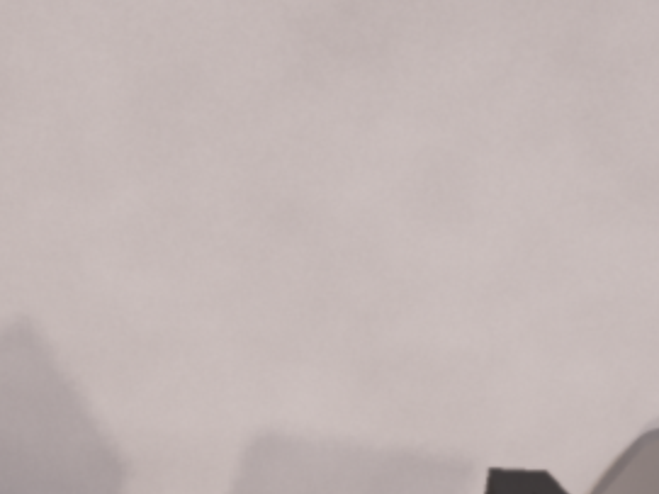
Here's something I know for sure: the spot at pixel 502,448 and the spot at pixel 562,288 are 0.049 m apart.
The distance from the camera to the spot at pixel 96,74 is 0.275 m.
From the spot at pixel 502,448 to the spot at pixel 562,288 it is 0.049 m.
